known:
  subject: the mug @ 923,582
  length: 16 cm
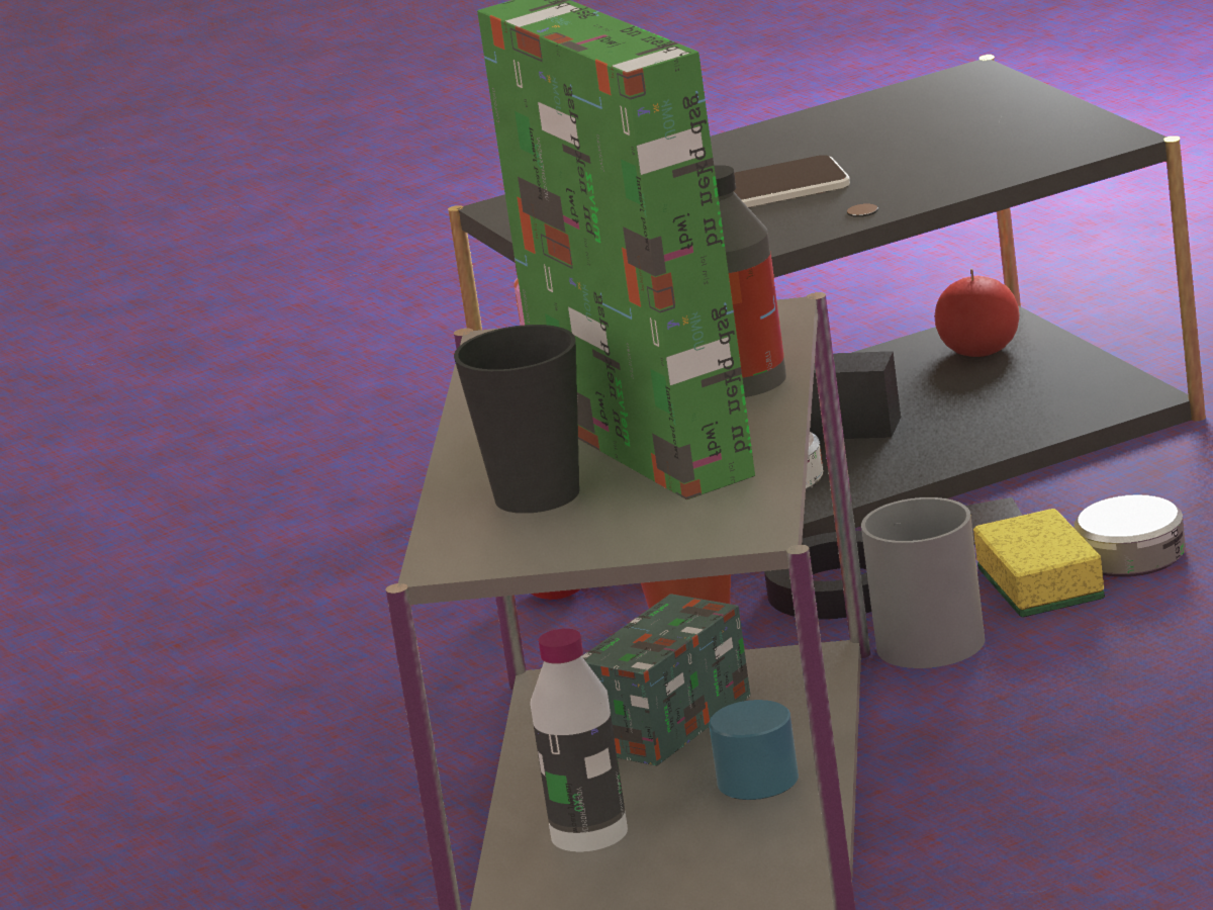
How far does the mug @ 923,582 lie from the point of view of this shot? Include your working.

Physical size = 16.0 cm, as given
Edges: (913, 499), (933, 667)
Apparent size = √((933 - 913)² + (667 - 499)²) = 169 px
Focal length ≈ 4690 px
Distance = focal length · physical size / apparent size = 4690 · 16.0 / 169 = 444.0 cm
